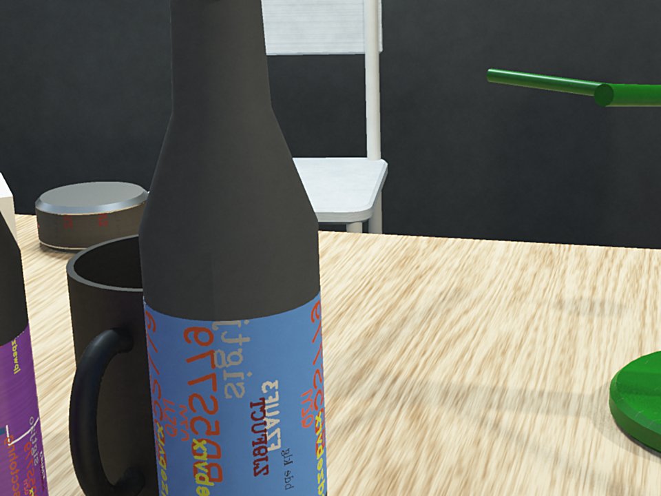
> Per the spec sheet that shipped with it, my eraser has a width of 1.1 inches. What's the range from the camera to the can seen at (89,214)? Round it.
Roughly 32 inches from the viewpoint.
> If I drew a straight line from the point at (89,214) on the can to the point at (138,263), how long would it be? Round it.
Around 13 inches, point to point.
